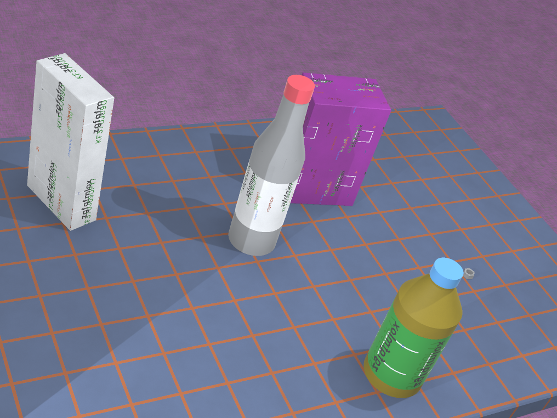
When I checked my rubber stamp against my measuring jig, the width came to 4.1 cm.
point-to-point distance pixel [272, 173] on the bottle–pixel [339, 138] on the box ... 14.7 cm
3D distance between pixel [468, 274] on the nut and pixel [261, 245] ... 27.4 cm
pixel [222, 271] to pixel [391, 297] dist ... 20.7 cm
